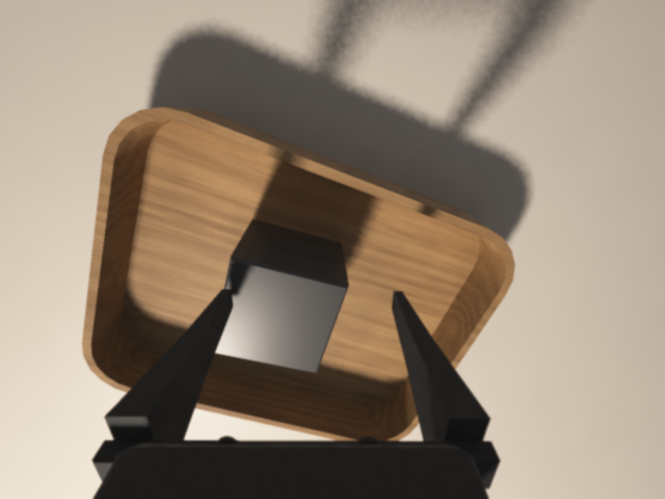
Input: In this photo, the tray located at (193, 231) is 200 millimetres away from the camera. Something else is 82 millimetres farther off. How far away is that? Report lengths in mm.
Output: 282 millimetres.
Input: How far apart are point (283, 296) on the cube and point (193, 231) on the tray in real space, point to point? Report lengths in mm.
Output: About 83 millimetres.
